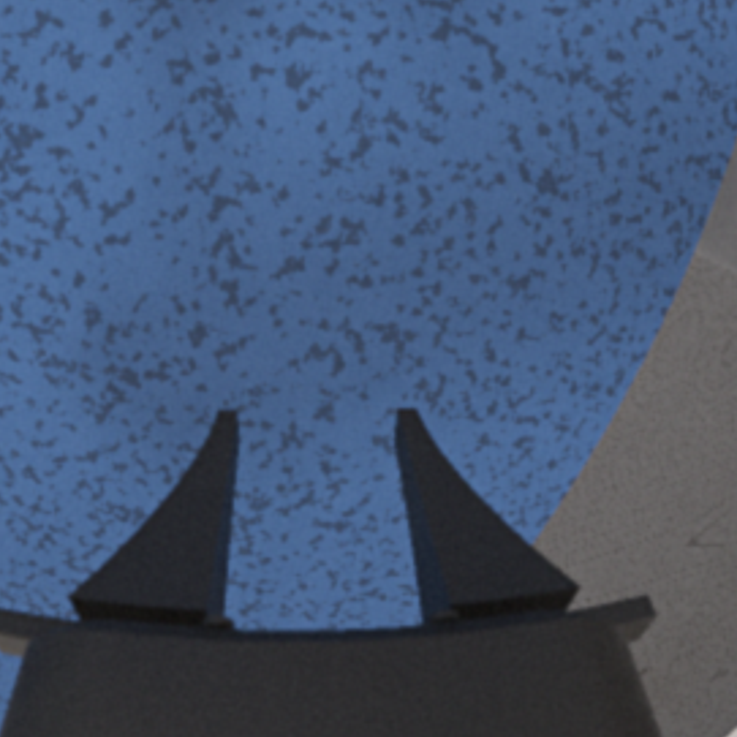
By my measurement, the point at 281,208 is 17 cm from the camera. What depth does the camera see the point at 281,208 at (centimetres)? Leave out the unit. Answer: 17
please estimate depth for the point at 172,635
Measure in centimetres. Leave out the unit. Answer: 7.8
